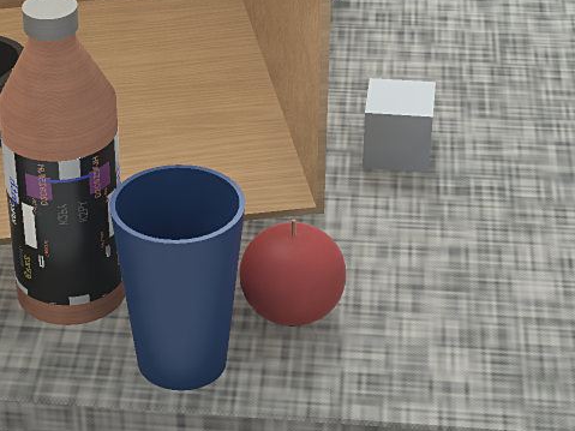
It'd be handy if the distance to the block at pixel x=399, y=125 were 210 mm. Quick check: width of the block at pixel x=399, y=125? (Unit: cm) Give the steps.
Depth ≈ 107.2 cm
Edges: (365, 122), (431, 127)
Size in the image = √((431 - 365)² + (127 - 122)²) = 66 px
Focal length ≈ 1660 px
Physical size = depth × size in the image / focal length = 107.2 × 66 / 1660 = 4.3 cm
